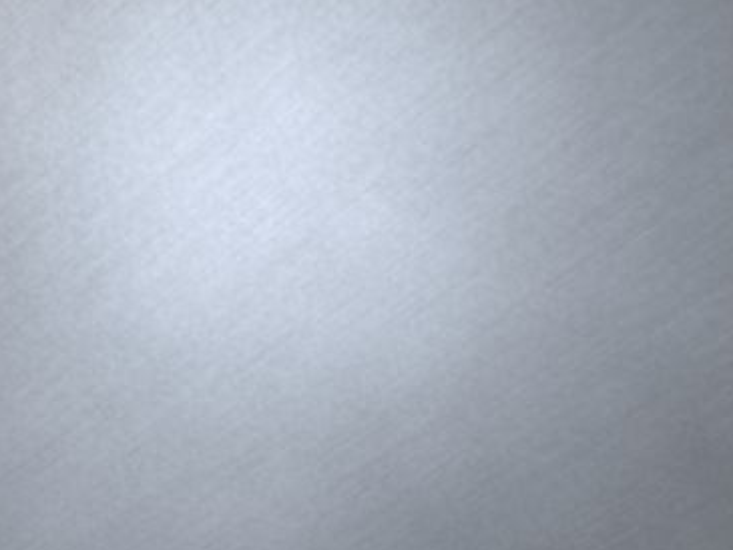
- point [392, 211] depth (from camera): 3.5in.
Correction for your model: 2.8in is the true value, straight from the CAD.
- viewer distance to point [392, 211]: 2.8in.
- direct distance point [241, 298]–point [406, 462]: 0.8in.
